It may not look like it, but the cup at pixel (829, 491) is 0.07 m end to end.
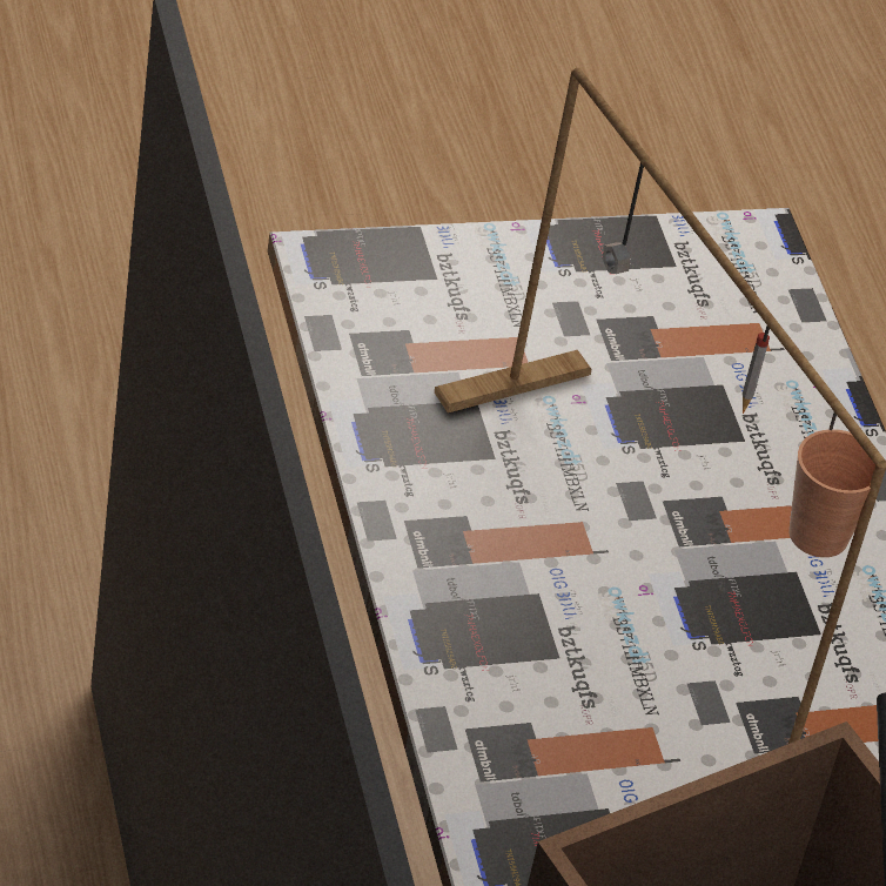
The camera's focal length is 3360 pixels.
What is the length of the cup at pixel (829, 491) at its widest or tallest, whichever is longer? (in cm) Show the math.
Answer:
Real span: about 7.0 cm (given)
So the length is 7.0 cm.
